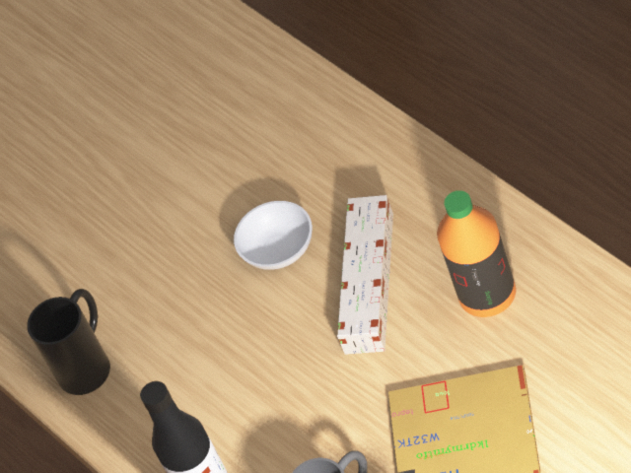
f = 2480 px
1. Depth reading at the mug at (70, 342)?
287 cm
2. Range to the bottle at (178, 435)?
267 cm
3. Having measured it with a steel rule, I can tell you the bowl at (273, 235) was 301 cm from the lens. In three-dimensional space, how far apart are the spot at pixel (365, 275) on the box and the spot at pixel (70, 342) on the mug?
35 cm
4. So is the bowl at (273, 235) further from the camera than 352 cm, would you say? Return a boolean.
False
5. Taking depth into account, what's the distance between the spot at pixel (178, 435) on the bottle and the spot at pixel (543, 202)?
119 cm
